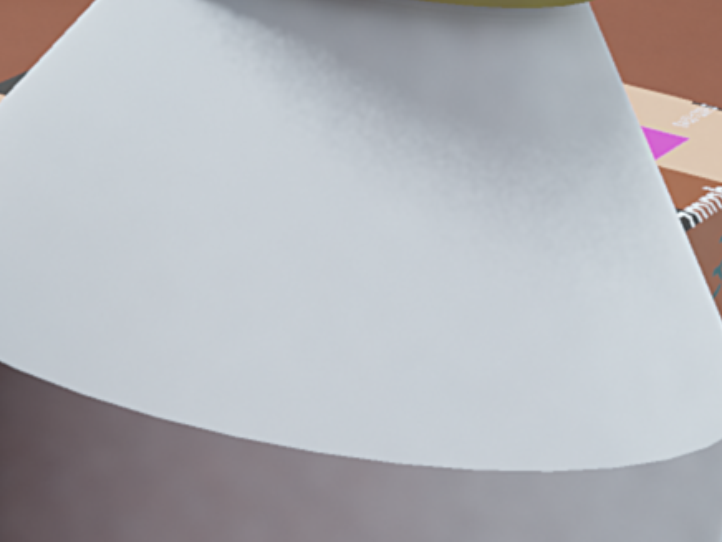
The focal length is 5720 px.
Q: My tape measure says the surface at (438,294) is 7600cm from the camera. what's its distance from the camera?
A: 7600cm can't be right. It looks like about 34.9cm.
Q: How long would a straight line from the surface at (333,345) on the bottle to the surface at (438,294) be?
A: 0.7cm
